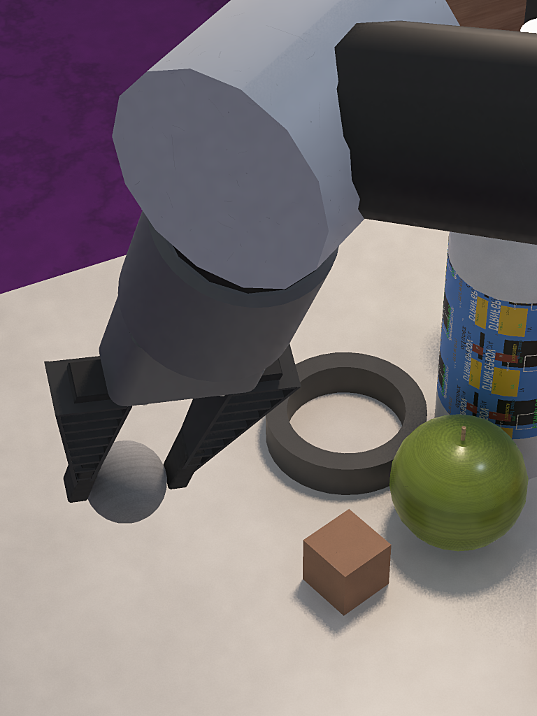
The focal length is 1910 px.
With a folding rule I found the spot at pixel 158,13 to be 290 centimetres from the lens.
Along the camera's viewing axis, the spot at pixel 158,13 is 290 centimetres out.
